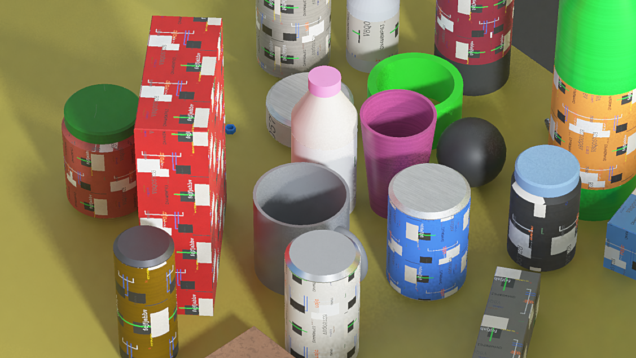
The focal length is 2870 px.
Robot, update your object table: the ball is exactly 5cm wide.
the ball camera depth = 205cm
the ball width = 5cm
